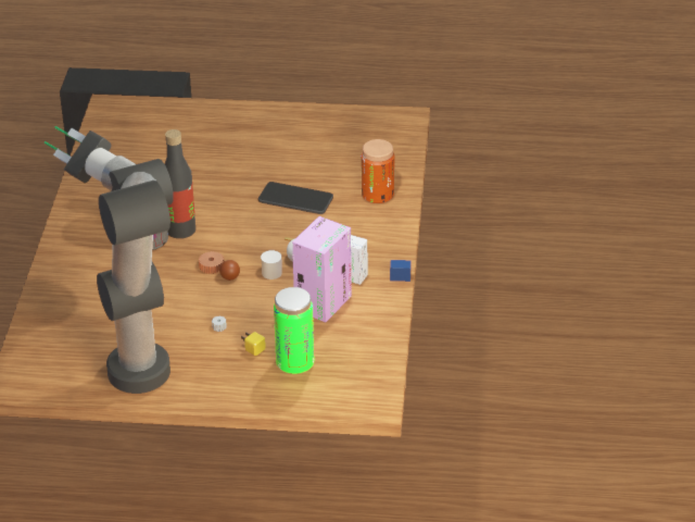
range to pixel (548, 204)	4.94 metres
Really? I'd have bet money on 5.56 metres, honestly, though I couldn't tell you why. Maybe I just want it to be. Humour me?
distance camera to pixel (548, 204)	4.94 metres
